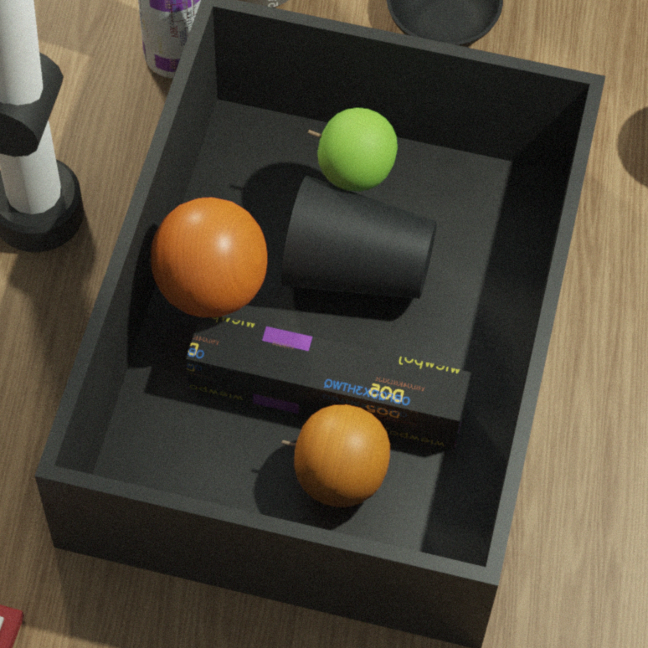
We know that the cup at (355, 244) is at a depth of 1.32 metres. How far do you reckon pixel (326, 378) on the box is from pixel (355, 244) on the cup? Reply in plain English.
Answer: I get 0.1 metres.
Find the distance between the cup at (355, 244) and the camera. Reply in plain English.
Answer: No need to estimate: it's 1.32 metres.
